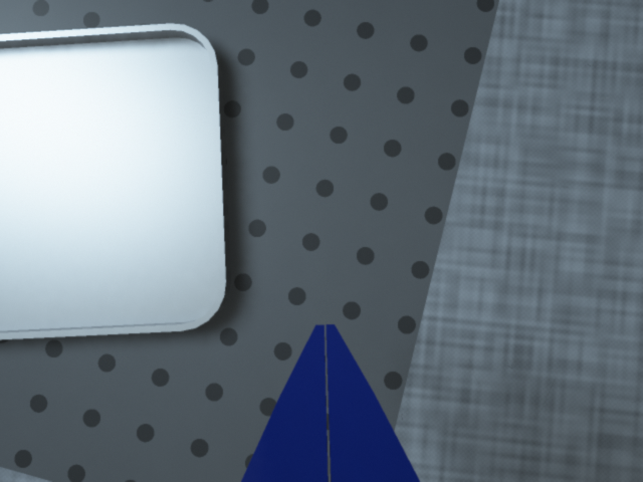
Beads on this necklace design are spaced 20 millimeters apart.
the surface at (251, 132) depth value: 236 millimeters
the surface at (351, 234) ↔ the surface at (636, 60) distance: 208 millimeters
